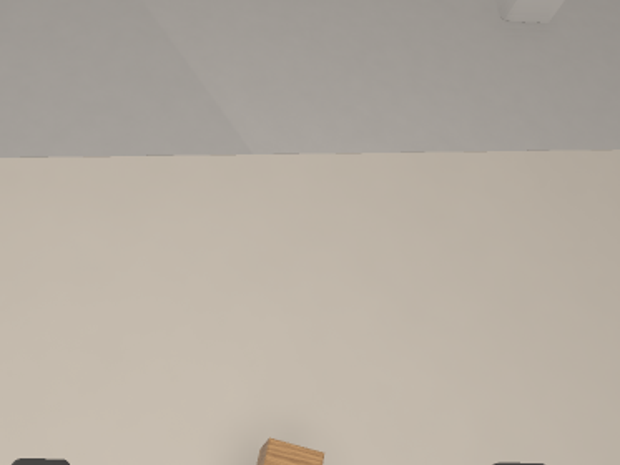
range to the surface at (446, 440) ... 46.1 cm
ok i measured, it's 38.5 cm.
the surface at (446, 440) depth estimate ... 38.5 cm
